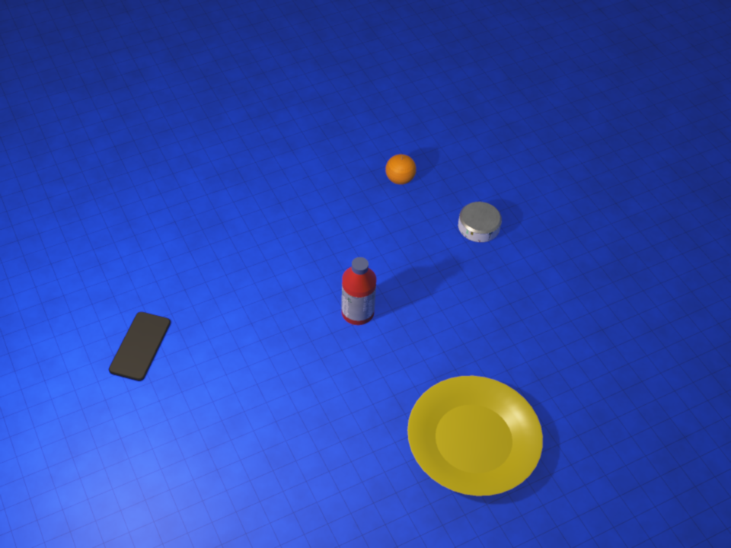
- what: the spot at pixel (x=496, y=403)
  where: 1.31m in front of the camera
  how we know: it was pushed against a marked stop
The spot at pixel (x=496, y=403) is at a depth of 1.31m.
